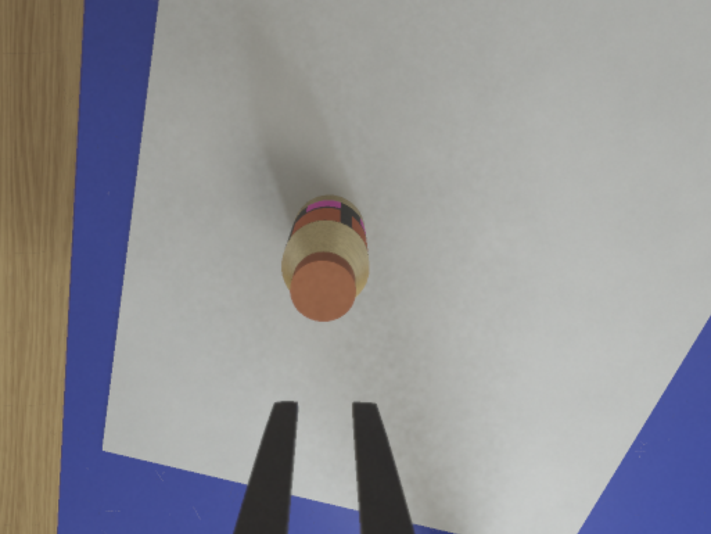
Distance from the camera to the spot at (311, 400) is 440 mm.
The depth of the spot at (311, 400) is 440 mm.
